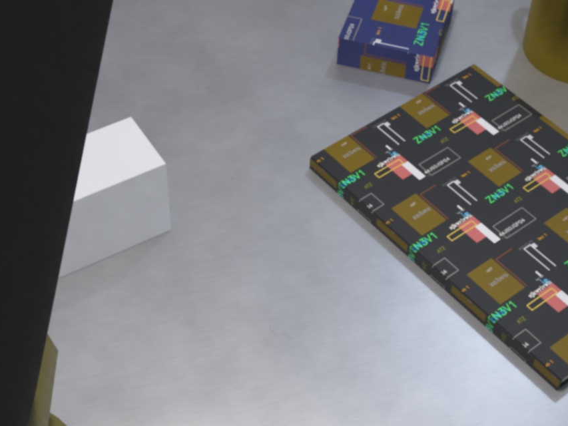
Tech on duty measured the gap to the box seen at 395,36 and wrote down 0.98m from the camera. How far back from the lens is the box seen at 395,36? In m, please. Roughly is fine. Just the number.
0.98

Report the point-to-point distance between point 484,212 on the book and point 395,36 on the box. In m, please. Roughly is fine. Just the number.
0.19

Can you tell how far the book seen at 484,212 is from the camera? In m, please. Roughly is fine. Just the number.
0.88

